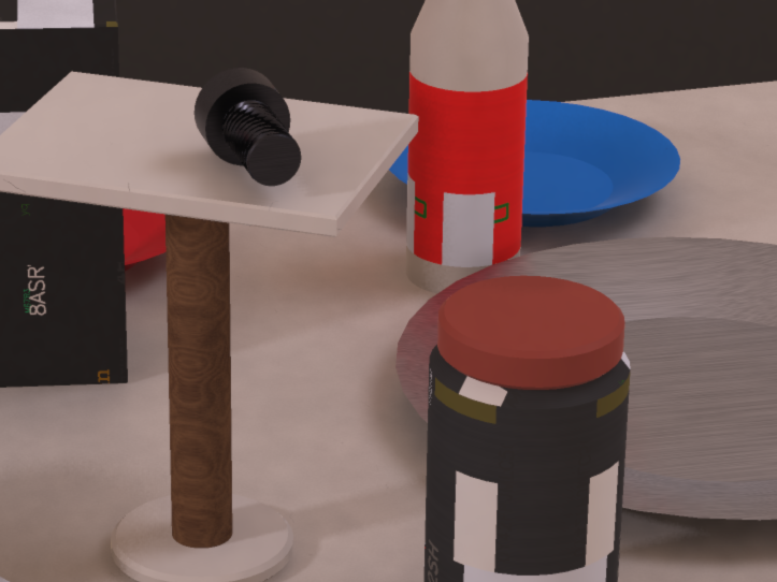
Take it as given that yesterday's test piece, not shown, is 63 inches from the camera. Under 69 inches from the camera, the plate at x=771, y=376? Yes
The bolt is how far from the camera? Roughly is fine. 40 inches
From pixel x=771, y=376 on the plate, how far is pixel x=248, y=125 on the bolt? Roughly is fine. 14 inches
